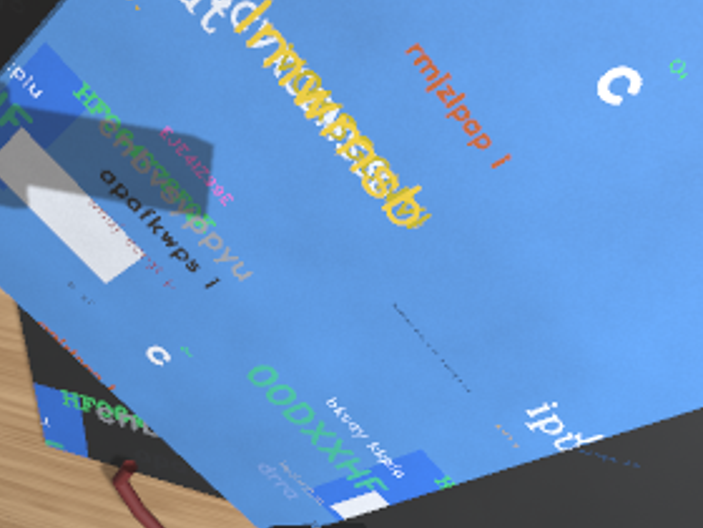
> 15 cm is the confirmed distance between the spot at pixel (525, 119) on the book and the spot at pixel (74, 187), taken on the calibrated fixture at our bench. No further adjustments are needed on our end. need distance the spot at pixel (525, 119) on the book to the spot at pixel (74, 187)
The 3D distance between the spot at pixel (525, 119) on the book and the spot at pixel (74, 187) comes to 15 cm.
